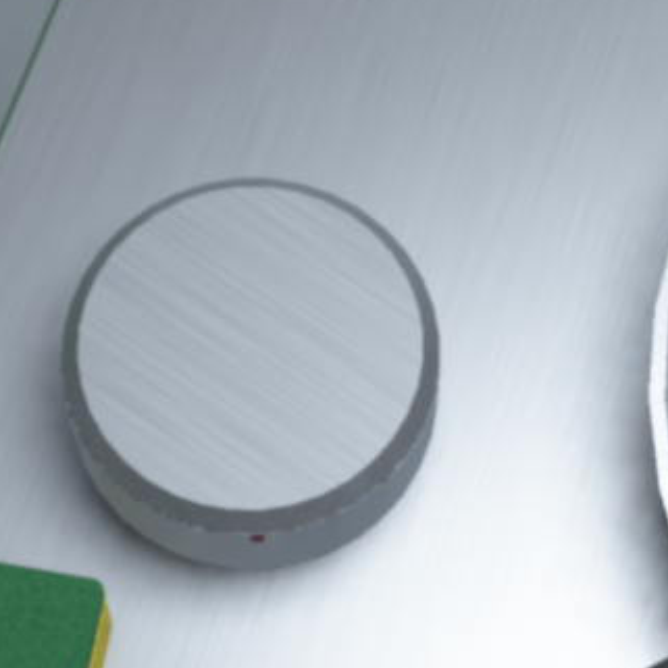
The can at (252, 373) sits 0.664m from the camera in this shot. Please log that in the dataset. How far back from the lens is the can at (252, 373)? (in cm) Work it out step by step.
Distance ≈ 66.4 cm (from the question)
So the depth is 66.4 cm.
